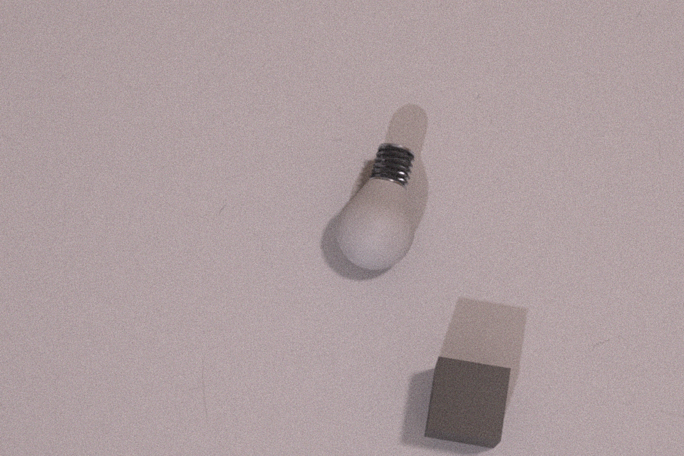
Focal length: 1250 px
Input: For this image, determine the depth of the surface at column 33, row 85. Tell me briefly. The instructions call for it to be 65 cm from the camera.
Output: About 56.4 cm.
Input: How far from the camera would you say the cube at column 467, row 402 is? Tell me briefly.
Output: Roughly 49.3 cm from the viewpoint.
